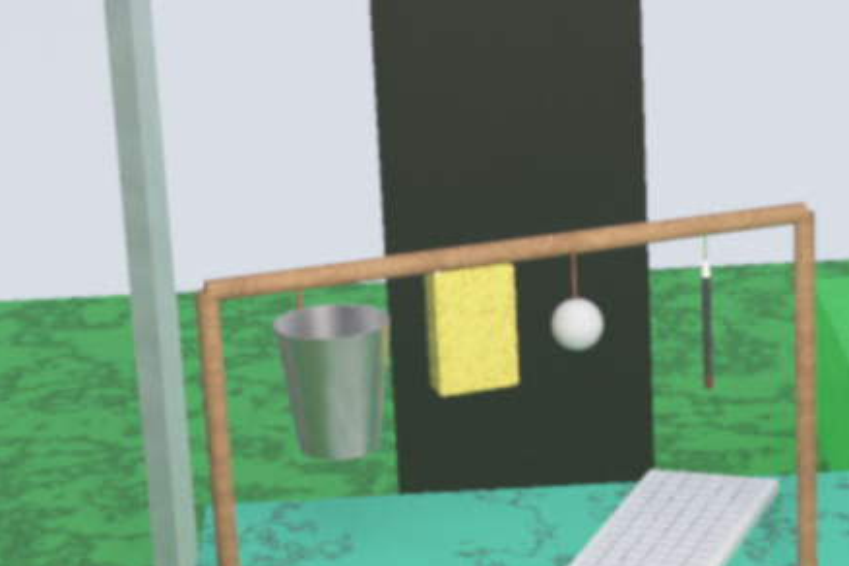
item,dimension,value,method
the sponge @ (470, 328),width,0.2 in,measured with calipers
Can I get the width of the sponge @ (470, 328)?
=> That 0.2 in doesn't fit this picture. I'd estimate 0.2 feet.
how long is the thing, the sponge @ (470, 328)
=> 0.3 feet
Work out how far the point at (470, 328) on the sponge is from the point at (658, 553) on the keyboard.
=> 1.5 feet
